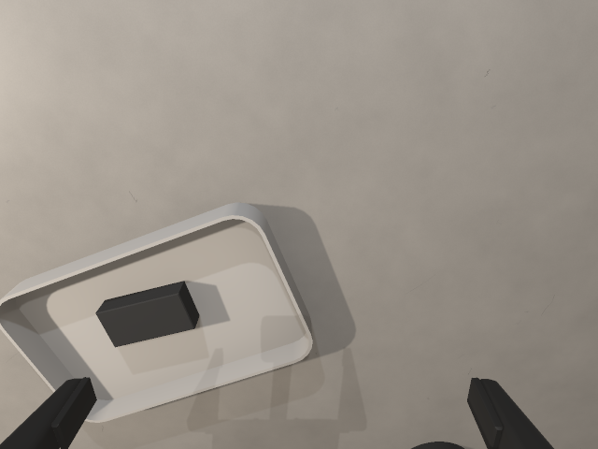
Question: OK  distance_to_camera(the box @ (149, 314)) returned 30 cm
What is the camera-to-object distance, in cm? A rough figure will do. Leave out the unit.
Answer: 30

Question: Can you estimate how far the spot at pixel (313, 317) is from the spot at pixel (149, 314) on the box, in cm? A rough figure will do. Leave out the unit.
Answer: 13

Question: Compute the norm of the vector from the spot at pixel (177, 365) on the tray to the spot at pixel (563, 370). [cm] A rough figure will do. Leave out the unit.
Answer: 34

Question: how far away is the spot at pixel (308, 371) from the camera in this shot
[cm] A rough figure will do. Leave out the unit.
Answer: 35

